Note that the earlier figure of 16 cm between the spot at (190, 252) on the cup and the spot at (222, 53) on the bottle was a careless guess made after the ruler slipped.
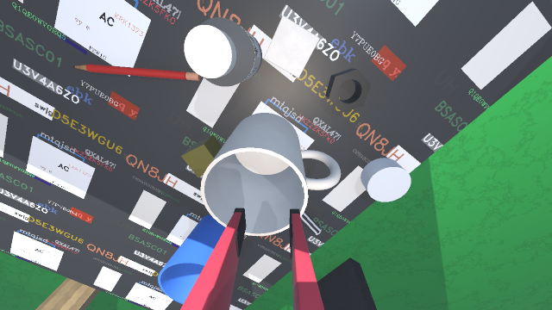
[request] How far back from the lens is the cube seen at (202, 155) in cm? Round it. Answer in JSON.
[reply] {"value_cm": 23}
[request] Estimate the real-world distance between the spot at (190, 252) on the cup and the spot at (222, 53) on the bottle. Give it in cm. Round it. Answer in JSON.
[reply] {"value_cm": 22}
